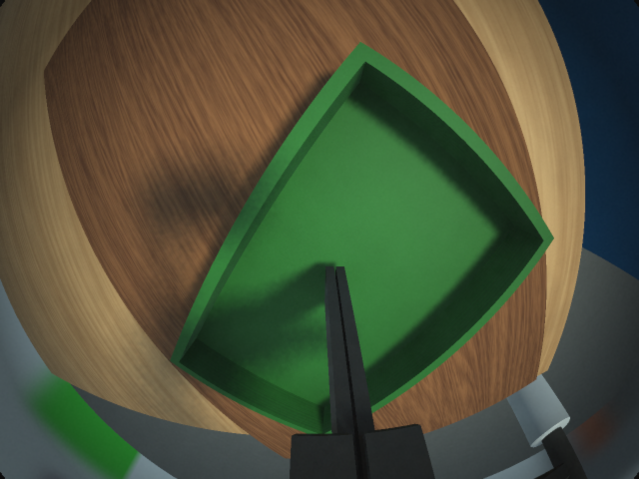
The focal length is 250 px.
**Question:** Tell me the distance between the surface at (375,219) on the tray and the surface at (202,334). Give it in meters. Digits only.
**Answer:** 0.145

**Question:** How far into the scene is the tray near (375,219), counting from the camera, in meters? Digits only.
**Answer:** 0.121

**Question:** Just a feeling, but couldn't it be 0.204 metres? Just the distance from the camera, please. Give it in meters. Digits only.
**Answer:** 0.121

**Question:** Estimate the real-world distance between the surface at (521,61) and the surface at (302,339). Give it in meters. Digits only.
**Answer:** 0.23

